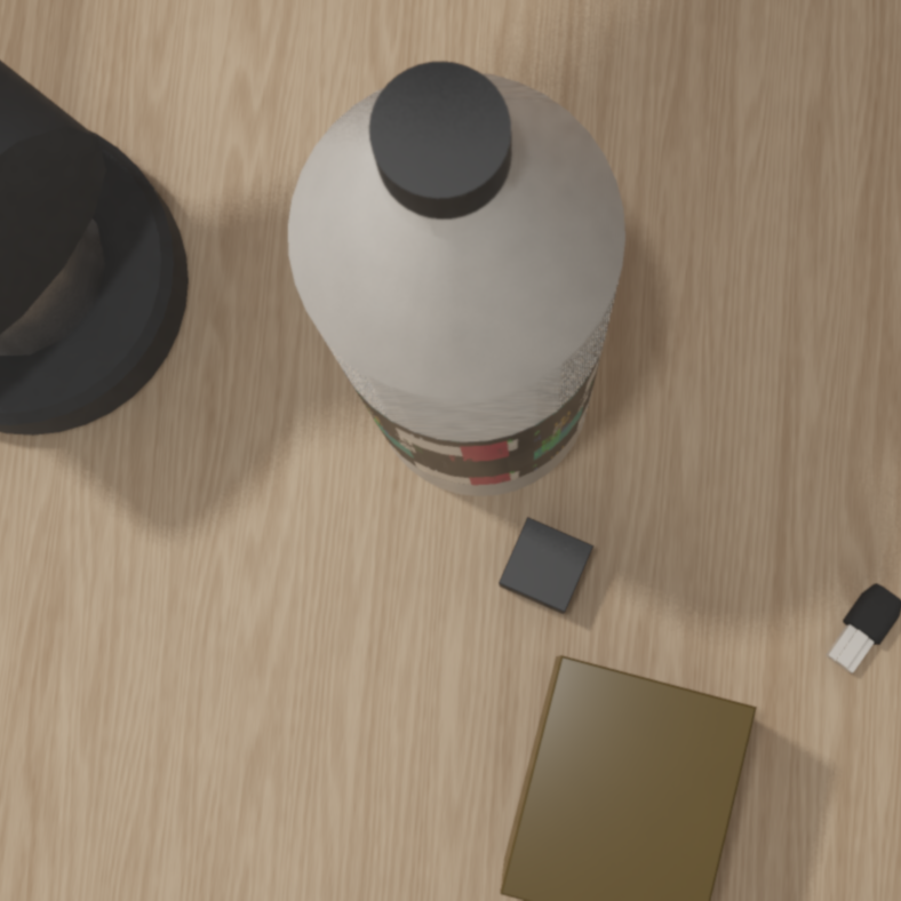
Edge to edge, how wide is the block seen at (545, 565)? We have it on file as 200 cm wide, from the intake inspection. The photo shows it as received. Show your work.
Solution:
200 cm can't be right, so I'll go by the picture.
Depth ≈ 59.5 cm
Endpoints: (513, 551), (578, 579)
Span in pixels = √((578 - 513)² + (579 - 551)²) = 71 px
Focal length ≈ 1550 px
Physical span = depth · span in pixels / focal length = 59.5 · 71 / 1550 = 2.7 cm
